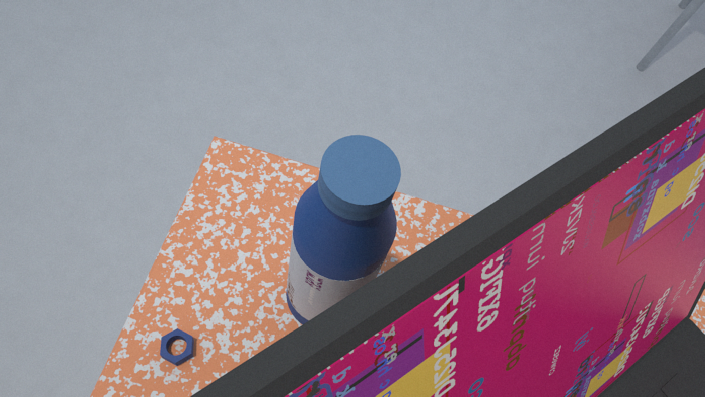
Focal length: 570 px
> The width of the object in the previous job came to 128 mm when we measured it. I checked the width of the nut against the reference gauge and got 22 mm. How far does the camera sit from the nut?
377 mm
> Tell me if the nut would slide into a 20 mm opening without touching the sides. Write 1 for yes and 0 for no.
0
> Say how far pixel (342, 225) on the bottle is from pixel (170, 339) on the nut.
176 mm
